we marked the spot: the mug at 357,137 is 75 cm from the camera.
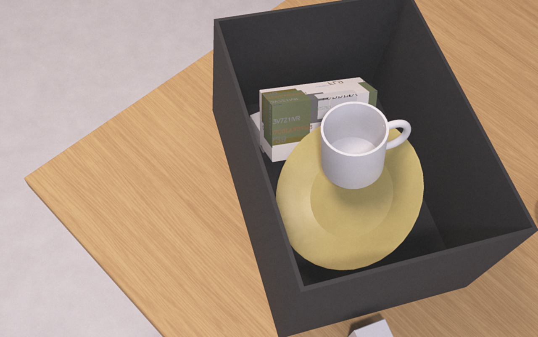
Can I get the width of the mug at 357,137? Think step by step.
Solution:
Distance = 75.0 cm (as stated)
Endpoints: (320, 130), (384, 158)
Apparent size = √((384 - 320)² + (158 - 130)²) = 70 px
Focal length ≈ 580 px
Physical size = distance · apparent size / focal length = 75.0 · 70 / 580 = 9.1 cm
